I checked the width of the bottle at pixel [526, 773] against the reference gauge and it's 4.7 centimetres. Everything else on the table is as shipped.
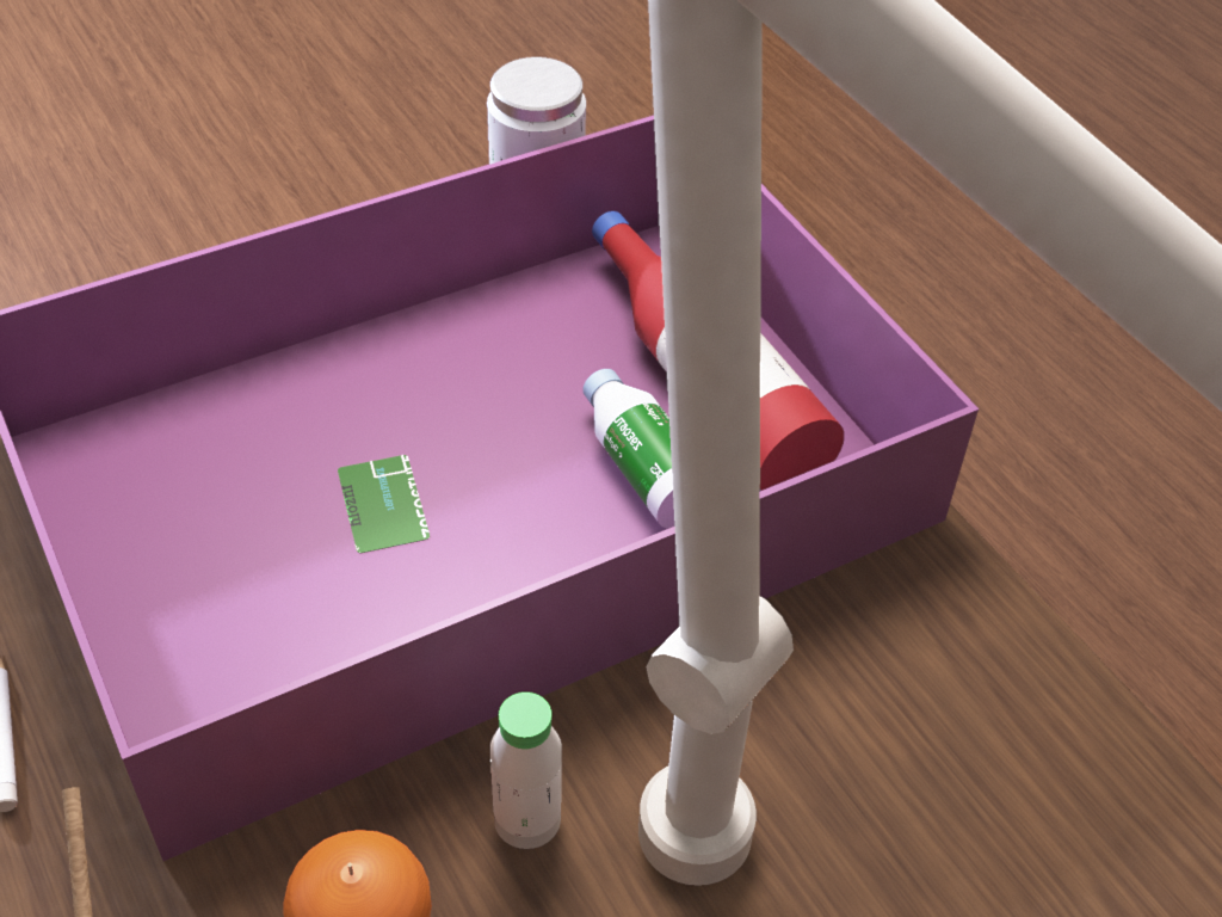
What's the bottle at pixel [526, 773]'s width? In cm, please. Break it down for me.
Actual span ≈ 4.7 cm (given)
There's nothing to calculate: the width is 4.7 cm.
